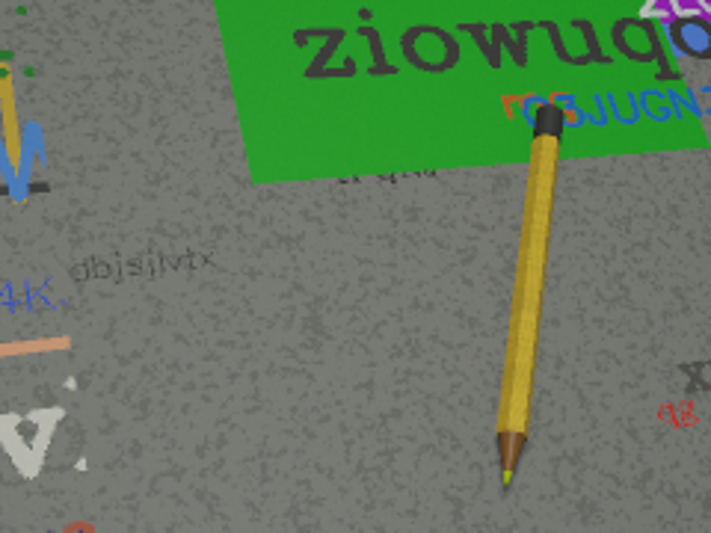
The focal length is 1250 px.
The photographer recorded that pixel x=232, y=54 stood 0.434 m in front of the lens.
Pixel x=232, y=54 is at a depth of 0.434 m.
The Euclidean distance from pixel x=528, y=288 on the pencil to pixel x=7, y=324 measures 0.155 m.
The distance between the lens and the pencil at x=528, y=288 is 0.396 m.
